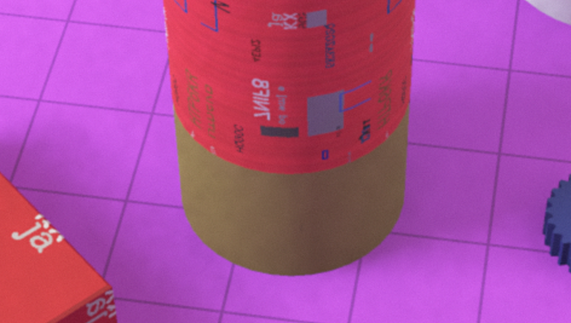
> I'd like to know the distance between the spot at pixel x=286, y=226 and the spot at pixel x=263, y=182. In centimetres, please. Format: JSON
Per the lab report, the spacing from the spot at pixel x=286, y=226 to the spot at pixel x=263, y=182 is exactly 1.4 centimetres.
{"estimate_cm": 1.4}
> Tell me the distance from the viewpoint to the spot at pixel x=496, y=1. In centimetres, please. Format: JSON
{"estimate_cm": 43.2}
